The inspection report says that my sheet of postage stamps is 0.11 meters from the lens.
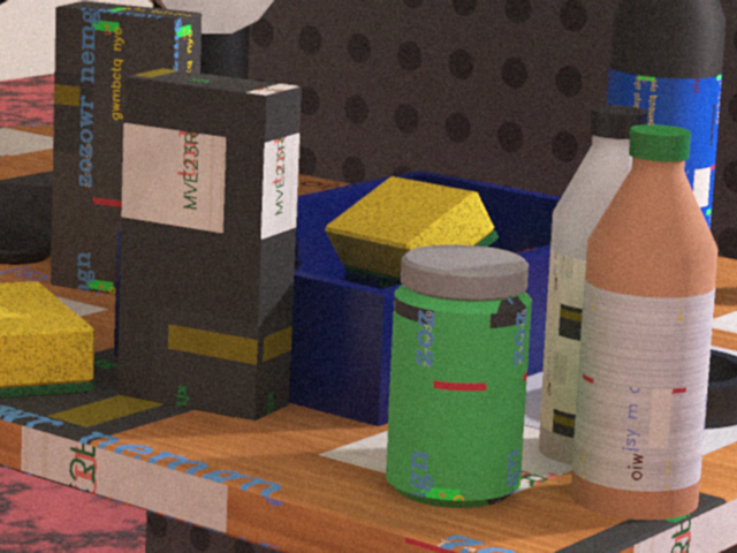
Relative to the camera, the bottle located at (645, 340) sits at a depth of 1.29 meters.
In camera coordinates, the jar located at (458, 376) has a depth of 1.3 meters.
